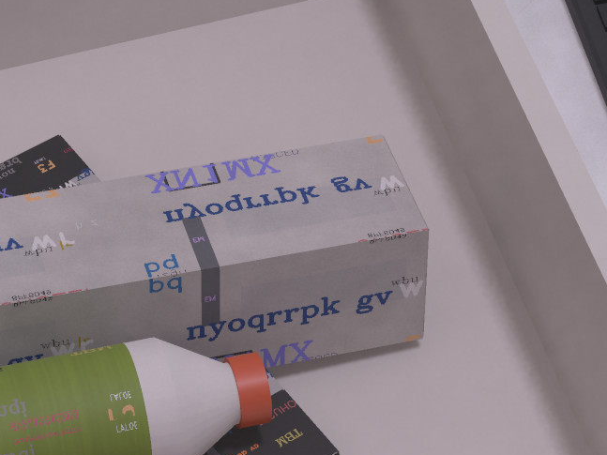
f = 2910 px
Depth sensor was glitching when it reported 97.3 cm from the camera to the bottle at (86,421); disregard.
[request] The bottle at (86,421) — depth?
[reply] I'd estimate 117.2 cm.
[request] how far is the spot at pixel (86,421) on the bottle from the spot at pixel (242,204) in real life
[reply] About 12.9 cm.
